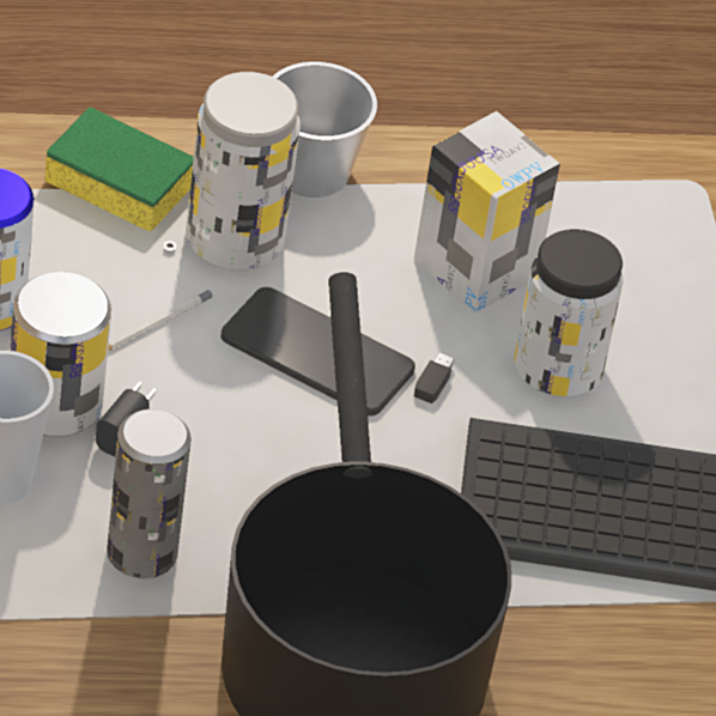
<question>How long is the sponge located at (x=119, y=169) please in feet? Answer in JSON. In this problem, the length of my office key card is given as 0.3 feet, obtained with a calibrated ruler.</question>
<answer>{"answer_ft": 0.4}</answer>
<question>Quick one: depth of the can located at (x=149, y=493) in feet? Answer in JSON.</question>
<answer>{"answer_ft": 10}</answer>
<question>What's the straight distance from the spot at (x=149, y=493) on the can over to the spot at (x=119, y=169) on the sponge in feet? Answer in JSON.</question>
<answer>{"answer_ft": 1.3}</answer>
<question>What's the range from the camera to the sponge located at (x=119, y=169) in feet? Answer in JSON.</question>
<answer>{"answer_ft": 11.1}</answer>
